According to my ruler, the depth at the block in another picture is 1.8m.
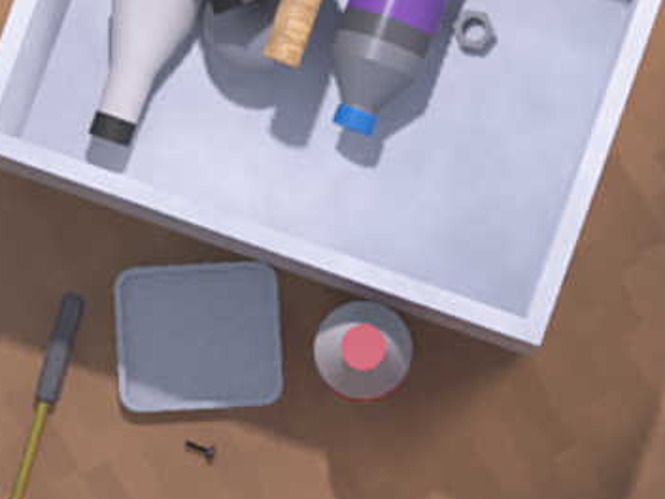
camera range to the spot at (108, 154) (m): 2.4
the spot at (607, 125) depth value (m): 2.3
